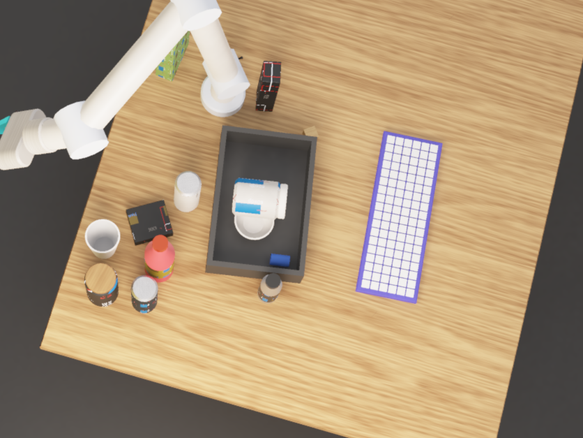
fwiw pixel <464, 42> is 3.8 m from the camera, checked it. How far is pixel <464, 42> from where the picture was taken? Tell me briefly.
Pixel <464, 42> has a depth from the camera of 3.8 m.
